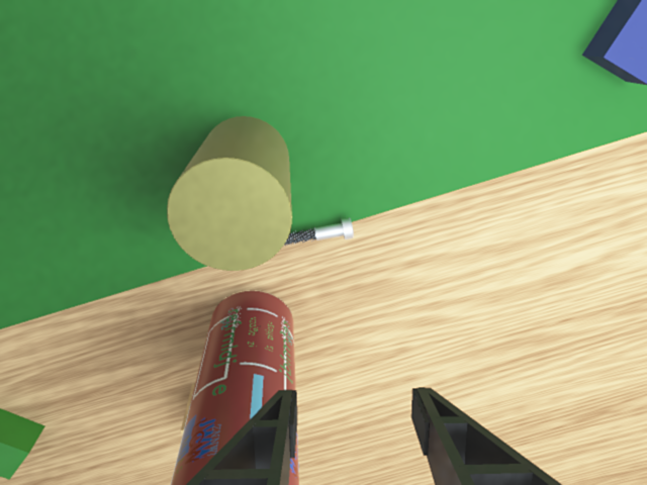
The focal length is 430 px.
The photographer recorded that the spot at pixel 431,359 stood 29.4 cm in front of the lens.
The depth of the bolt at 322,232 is 23.3 cm.
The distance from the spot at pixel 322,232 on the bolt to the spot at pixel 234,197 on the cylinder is 8.9 cm.
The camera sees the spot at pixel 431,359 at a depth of 29.4 cm.
